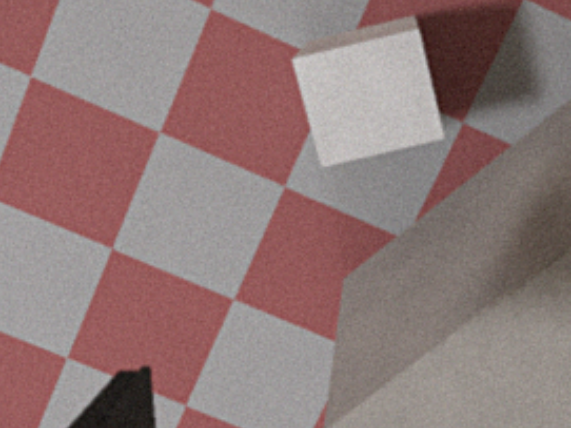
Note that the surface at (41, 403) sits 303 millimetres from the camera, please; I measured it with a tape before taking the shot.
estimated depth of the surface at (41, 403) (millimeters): 303
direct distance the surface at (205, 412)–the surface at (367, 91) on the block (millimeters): 138
